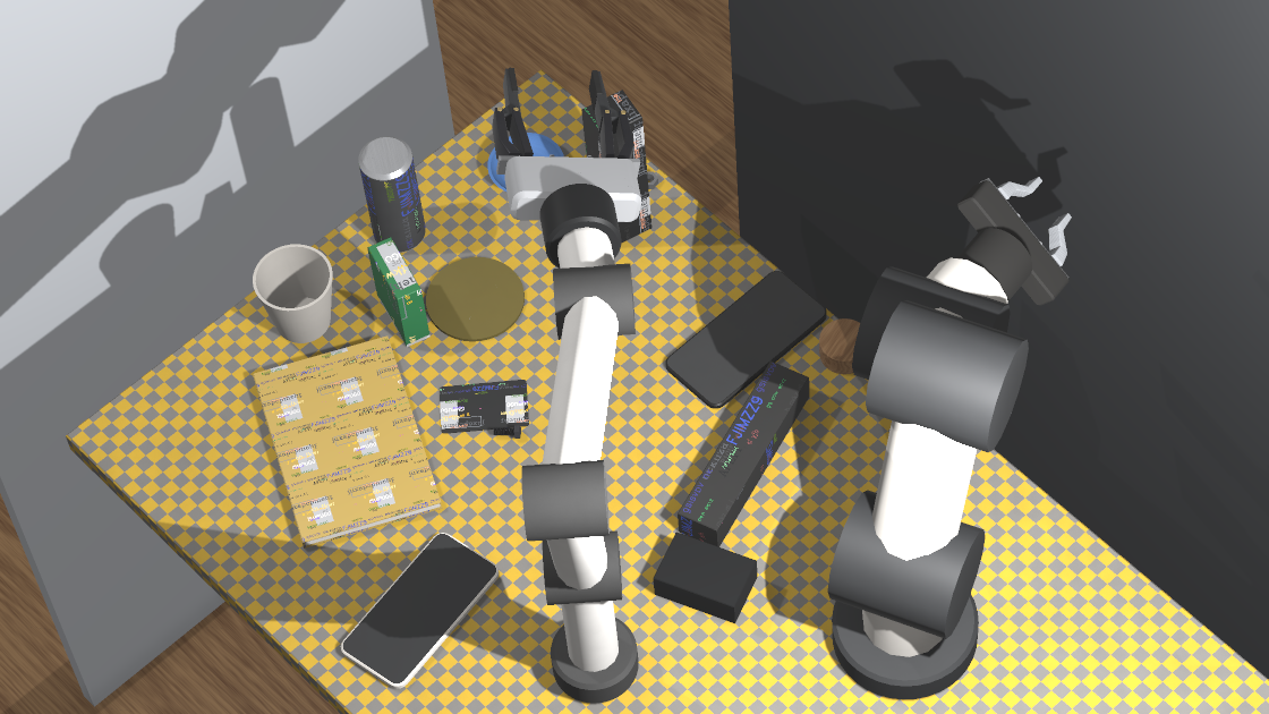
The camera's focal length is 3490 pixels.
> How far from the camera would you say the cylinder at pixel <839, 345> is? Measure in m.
Its depth is about 3.42 m.
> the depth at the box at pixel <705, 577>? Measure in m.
Its depth is about 3.28 m.
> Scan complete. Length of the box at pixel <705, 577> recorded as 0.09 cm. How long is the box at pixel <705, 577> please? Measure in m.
Roughly 0.09 m. The 0.09 cm figure must have the wrong number or unit.
